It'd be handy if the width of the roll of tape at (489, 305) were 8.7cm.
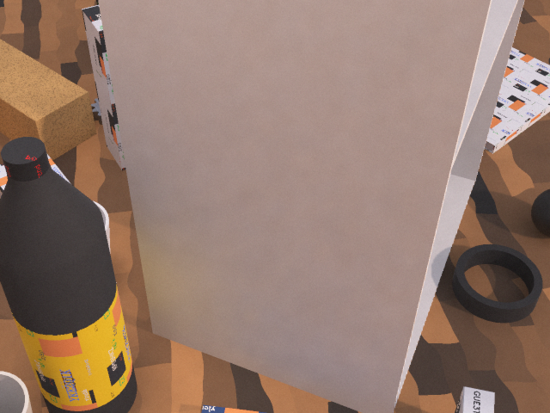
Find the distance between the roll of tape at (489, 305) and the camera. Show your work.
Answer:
Real span ≈ 9.2 cm
Edges: (454, 269), (538, 297)
Span in pixels = √((538 - 454)² + (297 - 269)²) = 89 px
Focal length ≈ 750 px
Depth = focal length × real span / span in pixels = 750 × 9.2 / 89 = 77.5 cm
